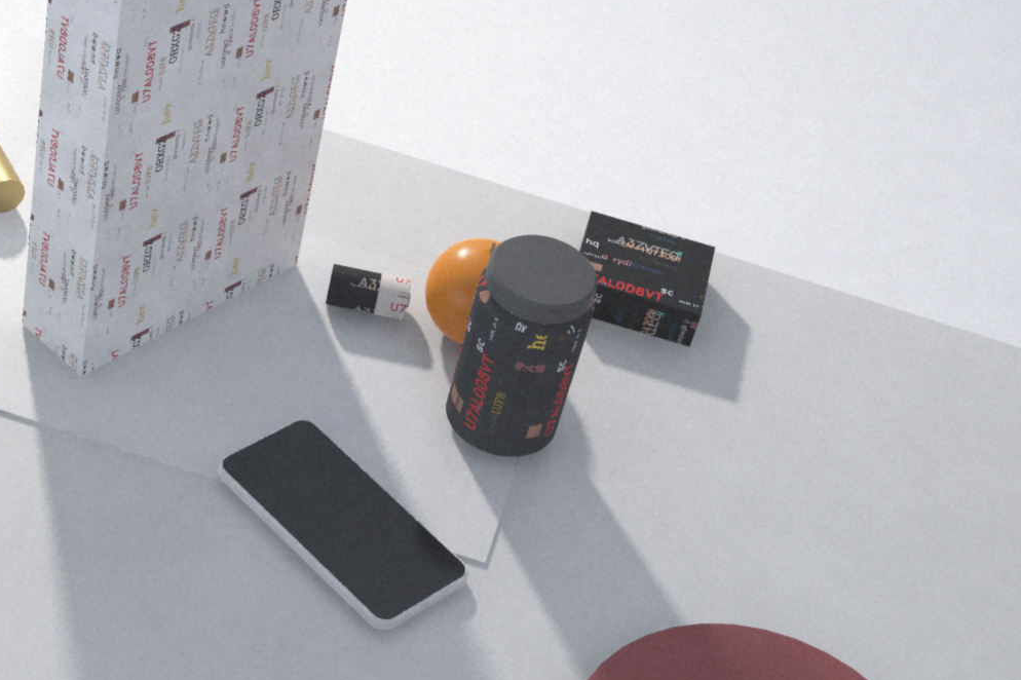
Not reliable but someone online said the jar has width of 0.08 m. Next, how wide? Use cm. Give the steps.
Distance ≈ 131.1 cm
Endpoints: (465, 330), (577, 360)
Size in the image = √((577 − 465)² + (360 − 330)²) = 116 px
Focal length ≈ 2260 px
True size = distance × size in the image / focal length = 131.1 × 116 / 2260 = 6.7 cm
